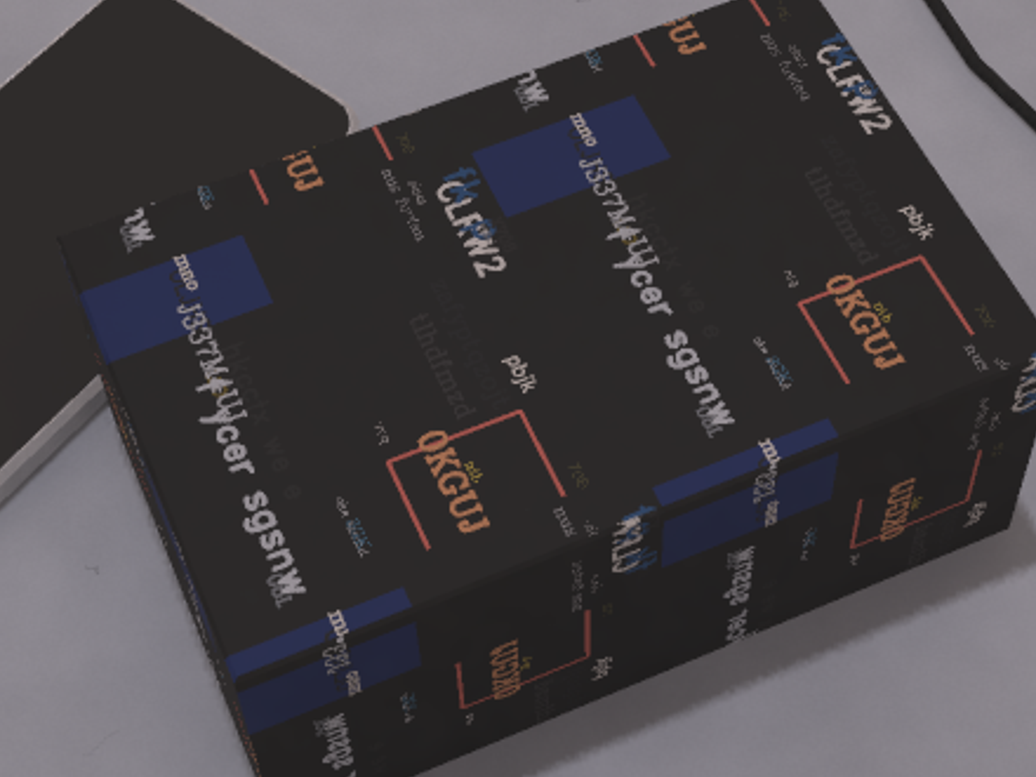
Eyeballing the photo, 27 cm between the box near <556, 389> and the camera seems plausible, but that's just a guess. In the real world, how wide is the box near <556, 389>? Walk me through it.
Depth ≈ 41.5 cm
Opposite edges: (160, 537), (966, 219)
Apparent size = √((966 − 160)² + (537 − 219)²) = 866 px
Focal length ≈ 2360 px
Physical size = depth × apparent size / focal length = 41.5 × 866 / 2360 = 15.2 cm
